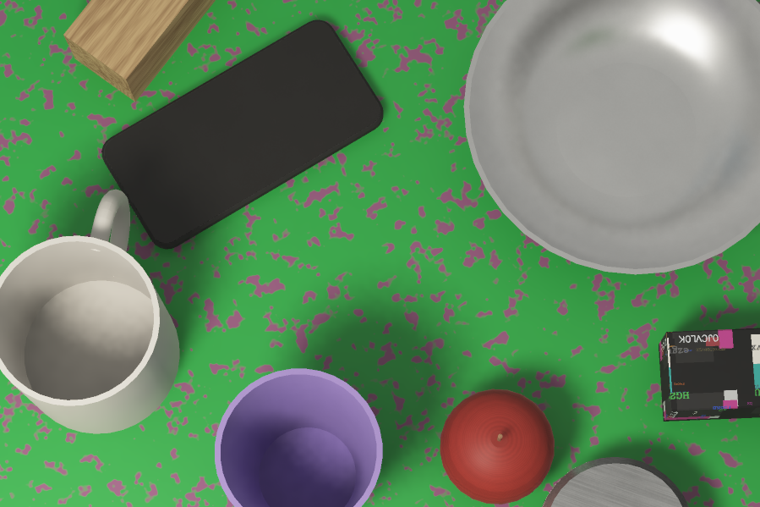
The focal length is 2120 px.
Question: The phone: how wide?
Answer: 74 mm

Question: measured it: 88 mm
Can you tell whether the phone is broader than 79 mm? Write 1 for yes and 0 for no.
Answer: 1

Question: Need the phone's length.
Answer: 179 mm

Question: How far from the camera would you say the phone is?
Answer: 1429 mm

